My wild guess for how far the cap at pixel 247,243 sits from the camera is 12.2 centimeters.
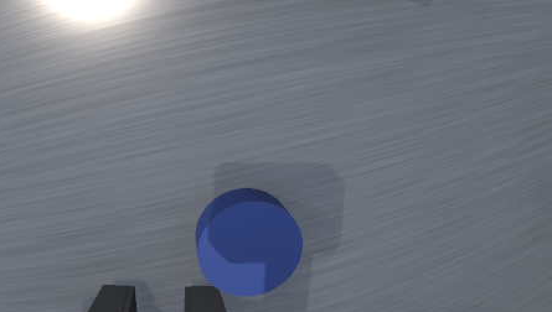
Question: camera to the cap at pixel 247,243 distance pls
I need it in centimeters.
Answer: 11 centimeters.

